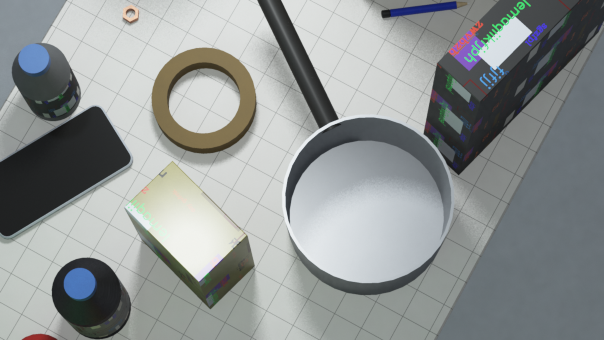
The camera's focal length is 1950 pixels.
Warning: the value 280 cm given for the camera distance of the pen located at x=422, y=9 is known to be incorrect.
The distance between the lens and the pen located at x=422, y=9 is 205 cm.
